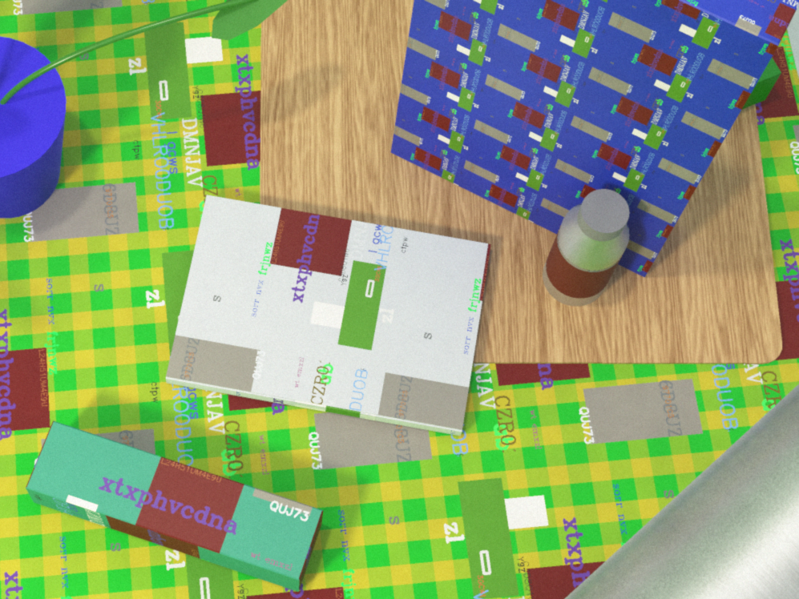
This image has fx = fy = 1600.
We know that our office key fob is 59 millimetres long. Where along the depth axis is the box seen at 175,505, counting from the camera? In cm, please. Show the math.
Real size ≈ 18.3 cm
Endpoints: (37, 460), (312, 551)
Apparent size = √((312 − 37)² + (551 − 460)²) = 290 px
Distance from the camera = focal length × real size / apparent size = 1600 × 18.3 / 290 = 101.0 cm
